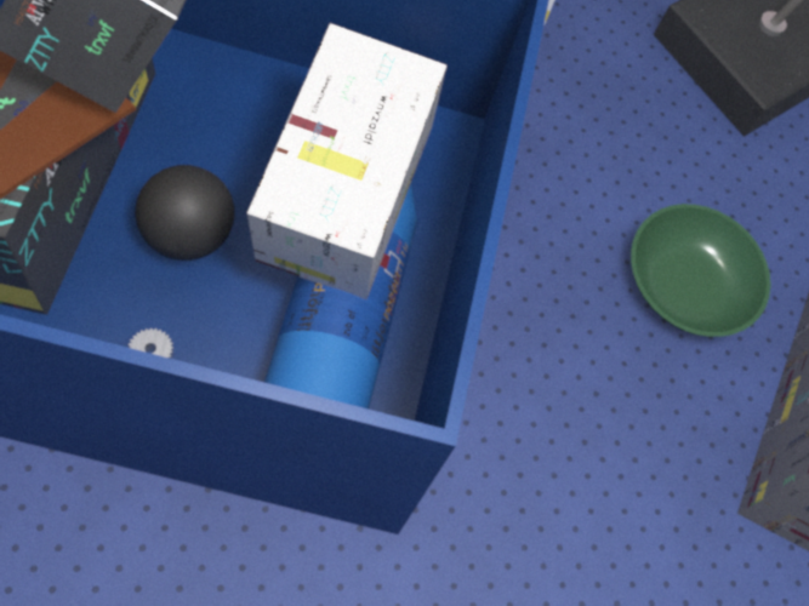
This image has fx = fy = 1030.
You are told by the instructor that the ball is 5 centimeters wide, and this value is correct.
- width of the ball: 5 centimeters.
